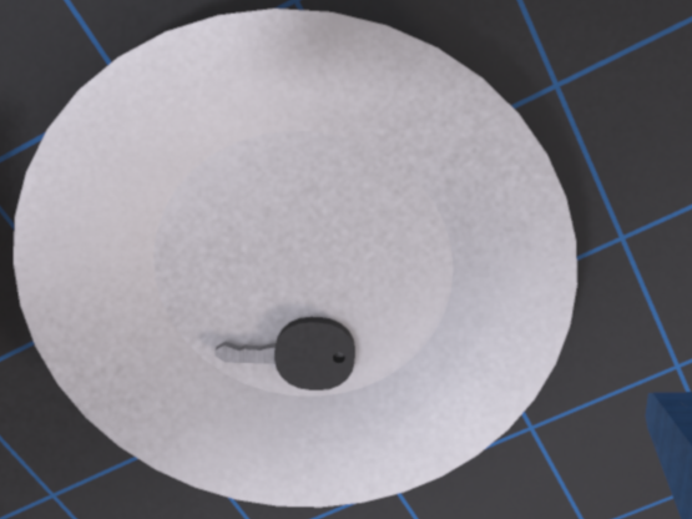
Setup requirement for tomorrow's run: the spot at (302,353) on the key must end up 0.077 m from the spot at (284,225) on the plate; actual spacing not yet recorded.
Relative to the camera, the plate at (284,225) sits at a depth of 0.239 m.
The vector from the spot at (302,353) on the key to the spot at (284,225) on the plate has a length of 0.043 m.
